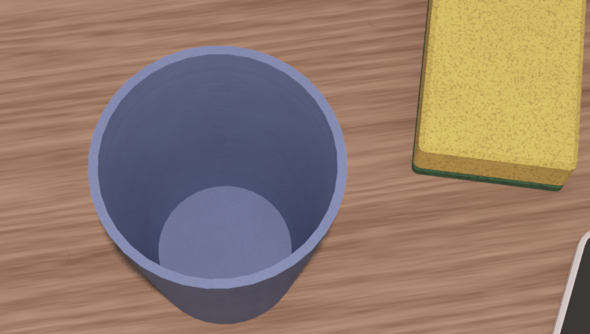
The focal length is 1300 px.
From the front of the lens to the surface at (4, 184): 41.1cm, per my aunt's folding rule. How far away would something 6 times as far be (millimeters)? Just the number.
2466

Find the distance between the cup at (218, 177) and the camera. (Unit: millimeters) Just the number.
404

